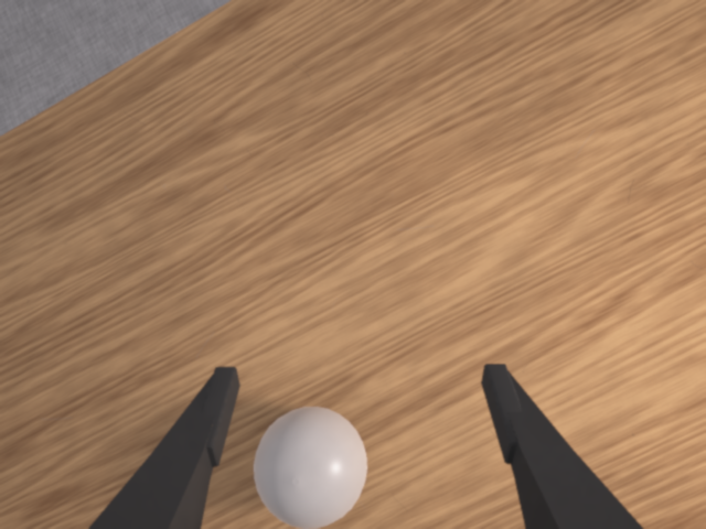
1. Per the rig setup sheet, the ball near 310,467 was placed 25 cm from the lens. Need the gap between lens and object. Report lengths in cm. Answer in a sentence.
It's 25 cm away.
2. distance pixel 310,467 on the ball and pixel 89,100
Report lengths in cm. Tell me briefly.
33.1 cm
